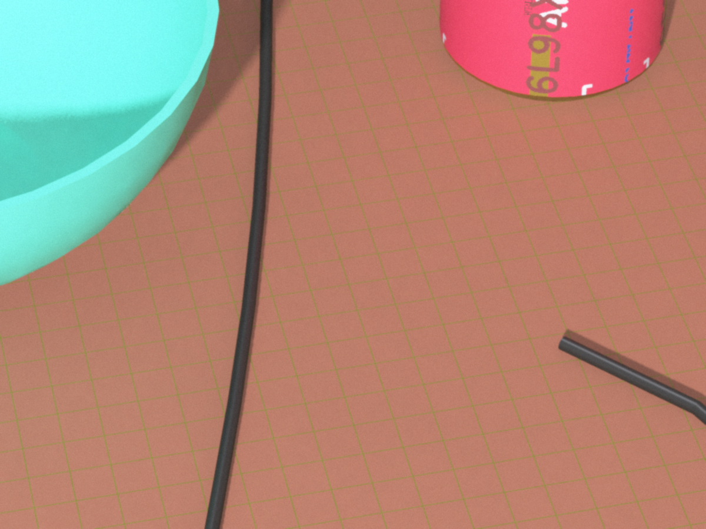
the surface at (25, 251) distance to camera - 72.6 cm
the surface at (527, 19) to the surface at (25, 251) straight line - 17 cm
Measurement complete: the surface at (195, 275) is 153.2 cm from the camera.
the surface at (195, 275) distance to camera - 153.2 cm
